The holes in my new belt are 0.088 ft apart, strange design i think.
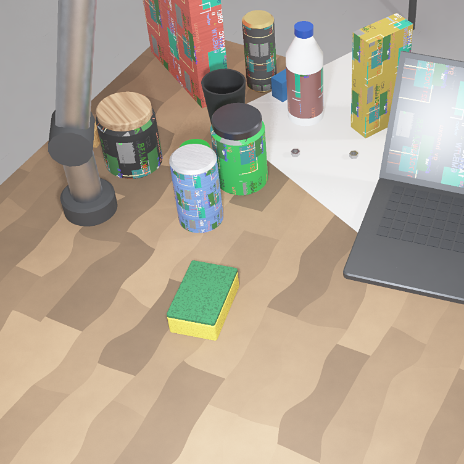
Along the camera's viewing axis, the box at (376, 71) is 4.7 ft out.
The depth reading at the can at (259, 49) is 5 ft.
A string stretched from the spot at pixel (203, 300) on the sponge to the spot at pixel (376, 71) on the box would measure 1.5 ft.
